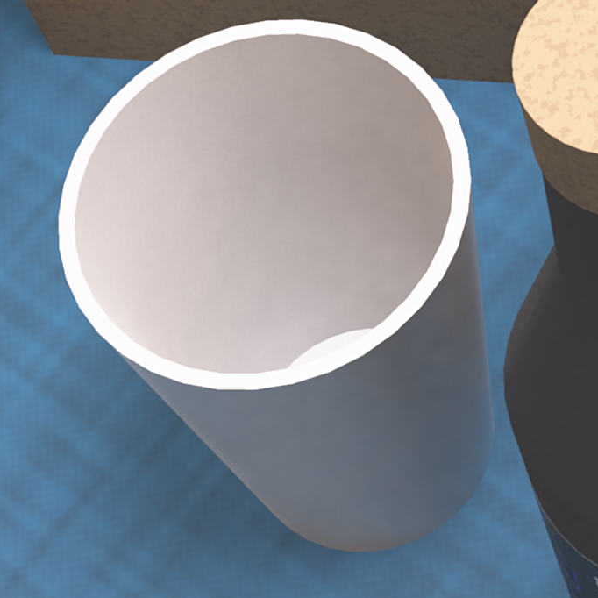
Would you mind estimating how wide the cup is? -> around 3 in
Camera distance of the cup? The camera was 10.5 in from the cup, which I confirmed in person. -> 10.5 in
